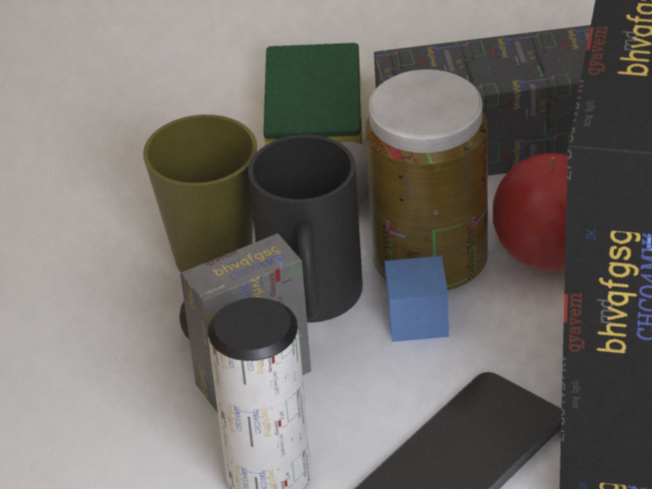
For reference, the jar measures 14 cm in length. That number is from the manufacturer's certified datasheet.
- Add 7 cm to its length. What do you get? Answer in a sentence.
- That would be 21 cm.
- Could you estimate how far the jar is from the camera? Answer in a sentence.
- The distance between the lens and the jar is 155 cm.
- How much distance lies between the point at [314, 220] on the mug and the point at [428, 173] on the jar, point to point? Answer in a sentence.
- As the crow flies, the point at [314, 220] on the mug to the point at [428, 173] on the jar is 9 cm.
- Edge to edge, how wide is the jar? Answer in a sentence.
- In reality, the jar is 9 cm wide.
